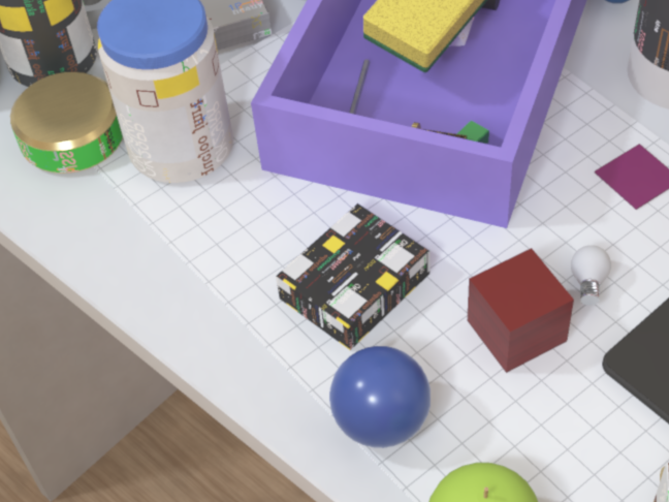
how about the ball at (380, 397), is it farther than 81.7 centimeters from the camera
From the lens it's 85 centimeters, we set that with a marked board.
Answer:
yep
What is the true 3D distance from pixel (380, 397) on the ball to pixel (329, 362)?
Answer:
about 10.8 centimeters
